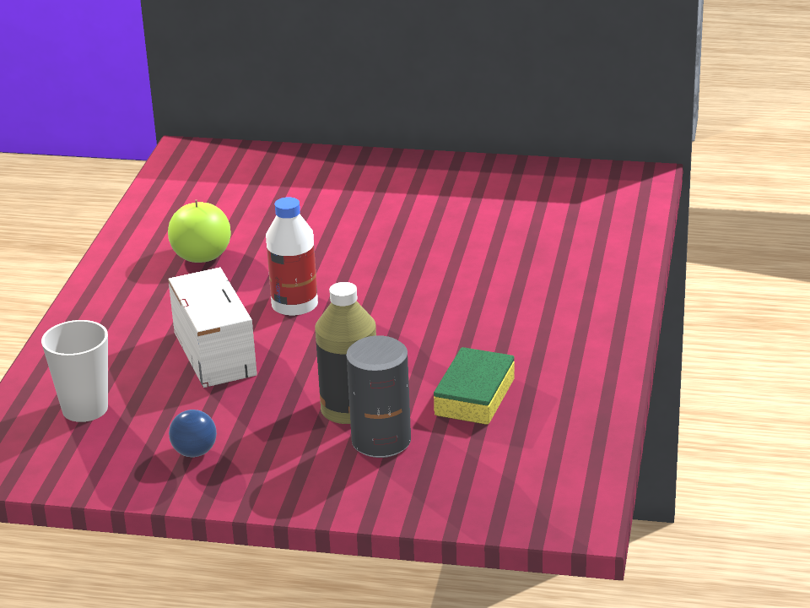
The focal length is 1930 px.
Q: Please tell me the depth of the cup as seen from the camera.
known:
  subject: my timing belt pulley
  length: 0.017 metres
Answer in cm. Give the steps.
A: Actual size ~ 11.4 cm
Endpoints: (74, 320), (74, 420)
Apparent size = 420 - 320 = 100 px
Distance = focal length * actual size / apparent size = 1930 * 11.4 / 100 = 220.0 cm
